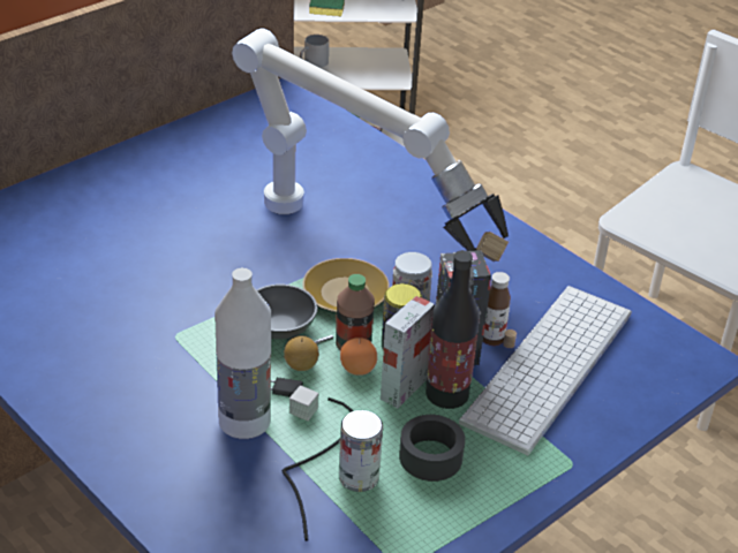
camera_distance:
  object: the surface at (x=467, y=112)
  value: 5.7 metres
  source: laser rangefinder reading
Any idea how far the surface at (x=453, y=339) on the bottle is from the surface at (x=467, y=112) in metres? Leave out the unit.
3.17
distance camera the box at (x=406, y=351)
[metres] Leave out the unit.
2.69
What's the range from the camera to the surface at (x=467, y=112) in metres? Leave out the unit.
5.7
